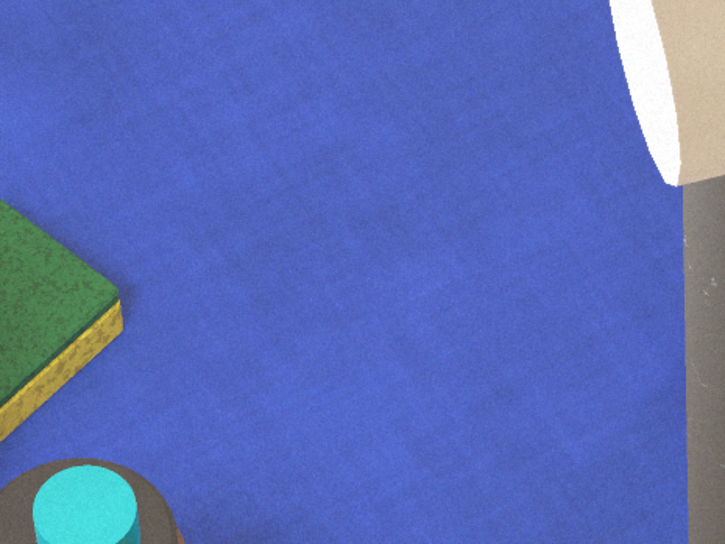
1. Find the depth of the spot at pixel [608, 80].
about 2.5 m
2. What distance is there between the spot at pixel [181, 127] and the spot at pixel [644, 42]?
about 0.8 m
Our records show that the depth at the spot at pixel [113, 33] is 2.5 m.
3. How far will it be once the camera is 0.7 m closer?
1.8 m
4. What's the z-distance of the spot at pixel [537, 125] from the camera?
about 2.5 m
